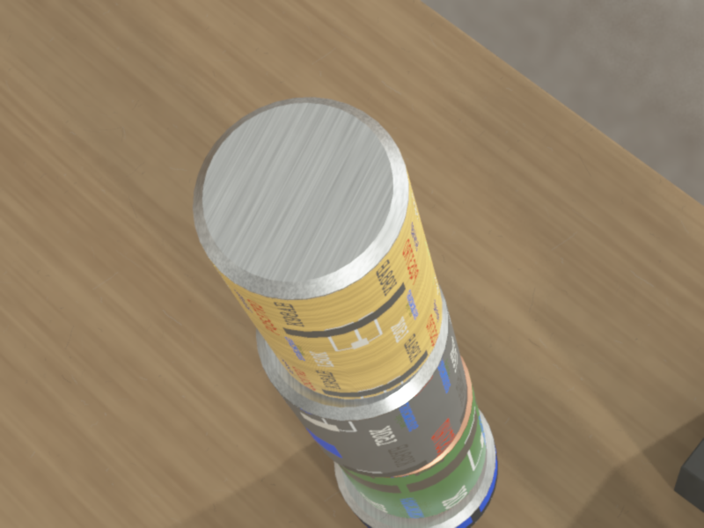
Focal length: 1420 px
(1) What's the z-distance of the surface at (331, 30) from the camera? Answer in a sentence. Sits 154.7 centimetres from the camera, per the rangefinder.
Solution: It's 154.7 centimetres away.
